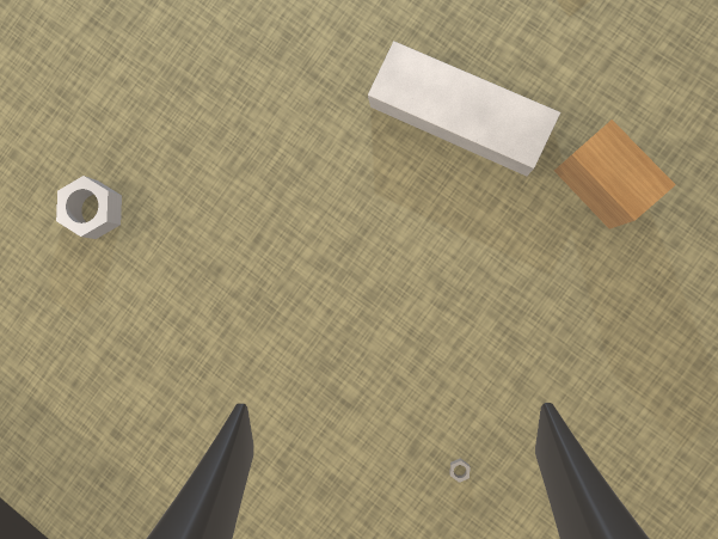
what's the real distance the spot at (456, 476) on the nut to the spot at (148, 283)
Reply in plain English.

They're about 10.3 inches apart.

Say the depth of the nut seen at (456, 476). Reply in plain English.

Depth: 16 inches.

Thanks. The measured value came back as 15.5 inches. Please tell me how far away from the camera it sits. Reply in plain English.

You said it's 15.5 inches.

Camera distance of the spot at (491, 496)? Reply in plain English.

15.5 inches.

